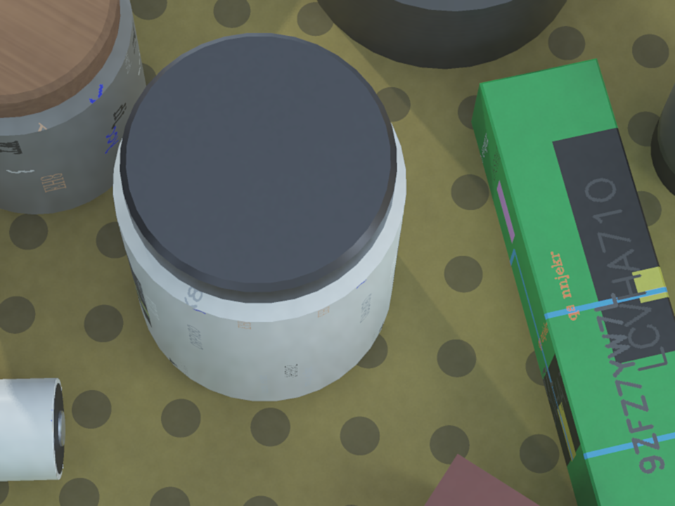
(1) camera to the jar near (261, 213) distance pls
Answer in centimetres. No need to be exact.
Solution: 56 centimetres
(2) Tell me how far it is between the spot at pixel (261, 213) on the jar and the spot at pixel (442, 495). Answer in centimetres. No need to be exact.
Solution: 11 centimetres
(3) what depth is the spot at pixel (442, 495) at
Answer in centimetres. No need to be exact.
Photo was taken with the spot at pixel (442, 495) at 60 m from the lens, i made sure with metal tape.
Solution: About 60 centimetres, going by the photo. Is 60 m a typo?
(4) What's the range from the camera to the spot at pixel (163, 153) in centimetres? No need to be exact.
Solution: 56 centimetres
